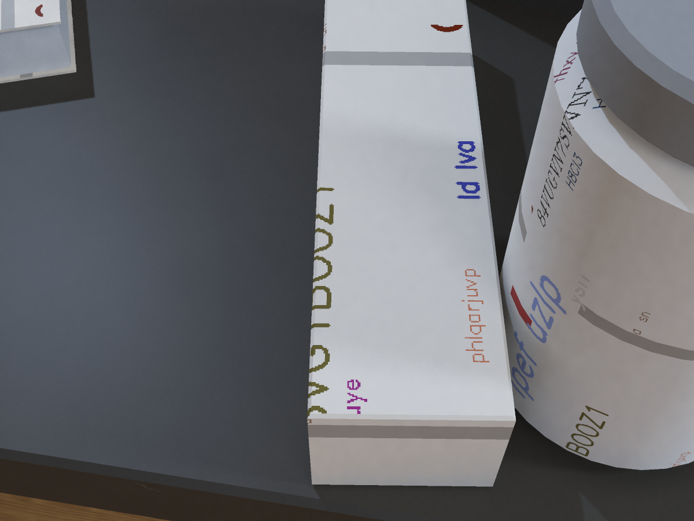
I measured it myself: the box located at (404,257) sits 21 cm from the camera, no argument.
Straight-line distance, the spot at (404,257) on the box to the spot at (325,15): 9.8 cm.
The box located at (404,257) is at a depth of 21 cm.
